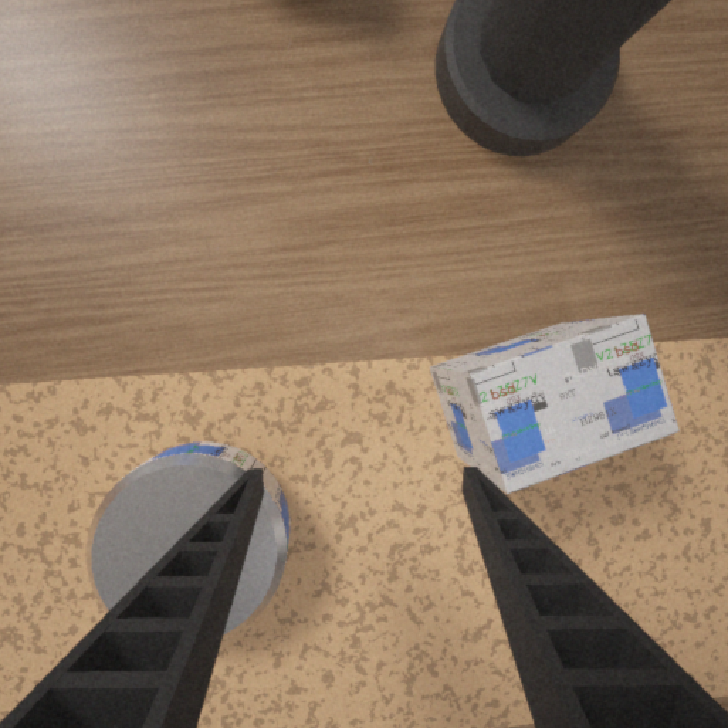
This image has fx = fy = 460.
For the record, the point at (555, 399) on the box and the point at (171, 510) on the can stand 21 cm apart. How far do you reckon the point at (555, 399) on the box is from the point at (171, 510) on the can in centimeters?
21
